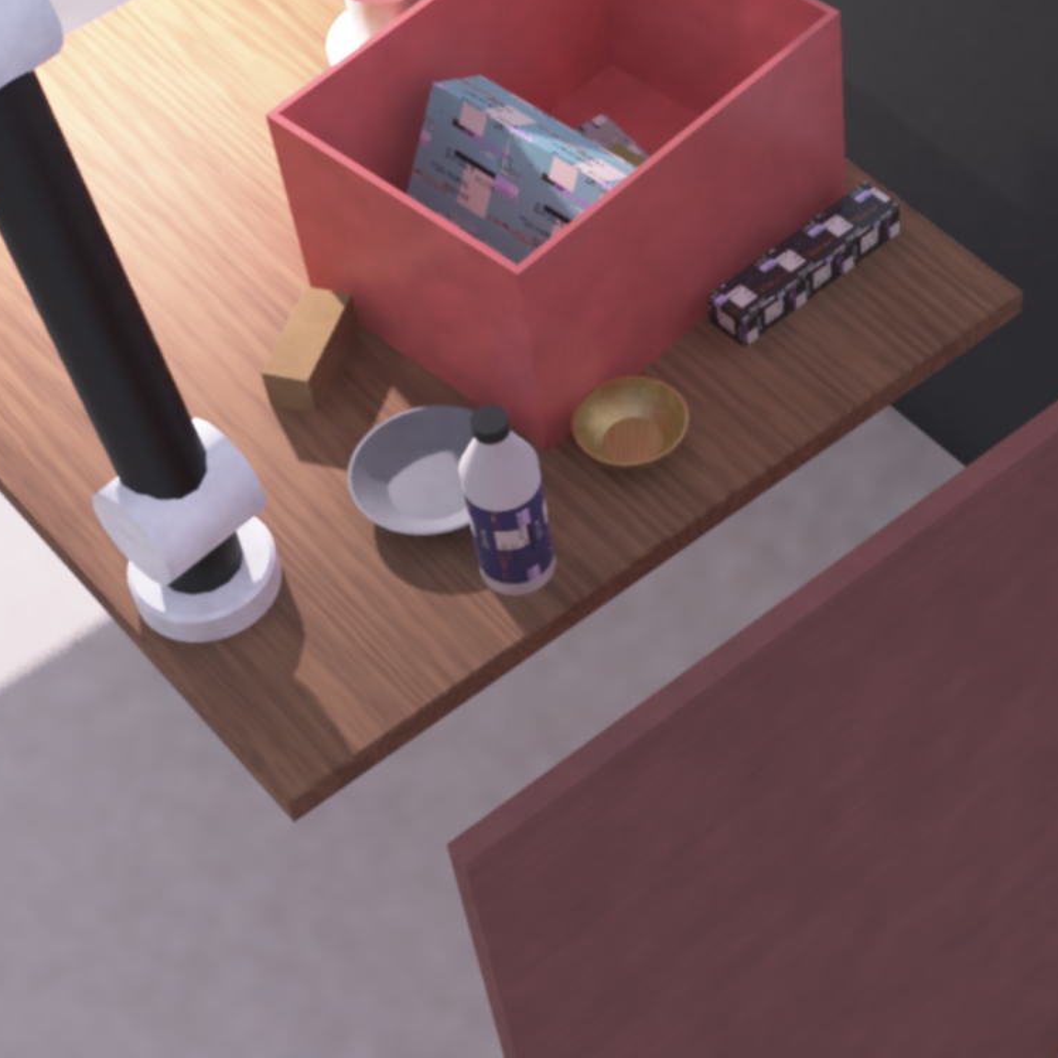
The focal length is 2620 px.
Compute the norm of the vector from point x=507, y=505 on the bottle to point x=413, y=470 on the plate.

0.2 m.

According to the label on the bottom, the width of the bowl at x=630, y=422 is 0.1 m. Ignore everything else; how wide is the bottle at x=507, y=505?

0.06 m.

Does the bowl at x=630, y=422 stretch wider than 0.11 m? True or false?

False.

